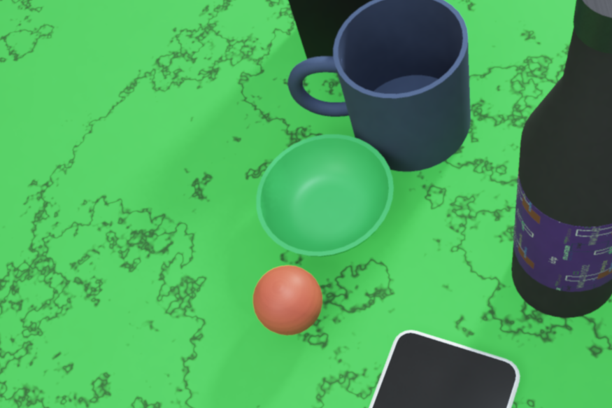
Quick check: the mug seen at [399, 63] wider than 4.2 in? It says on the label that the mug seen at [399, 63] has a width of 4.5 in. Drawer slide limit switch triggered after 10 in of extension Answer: yes
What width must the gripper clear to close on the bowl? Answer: 3.8 in
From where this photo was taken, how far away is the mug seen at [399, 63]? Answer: It's 22.4 in away.
